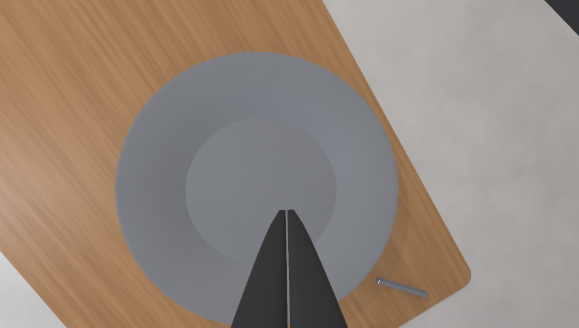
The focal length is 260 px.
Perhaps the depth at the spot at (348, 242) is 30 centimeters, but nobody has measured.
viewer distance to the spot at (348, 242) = 23 centimeters.
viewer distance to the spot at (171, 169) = 22 centimeters.
